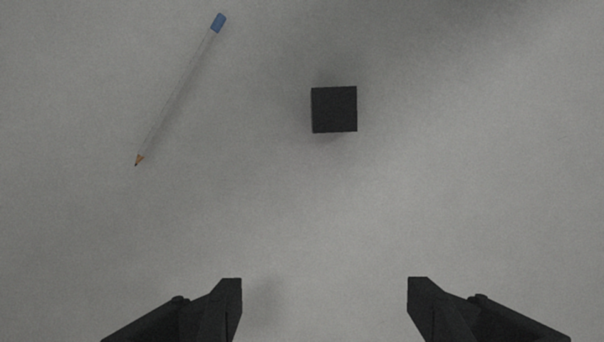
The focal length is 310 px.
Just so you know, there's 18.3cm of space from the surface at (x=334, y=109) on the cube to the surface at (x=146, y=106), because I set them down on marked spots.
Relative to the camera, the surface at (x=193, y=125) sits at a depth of 30.7cm.
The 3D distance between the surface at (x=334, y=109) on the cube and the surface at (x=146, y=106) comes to 18.3cm.
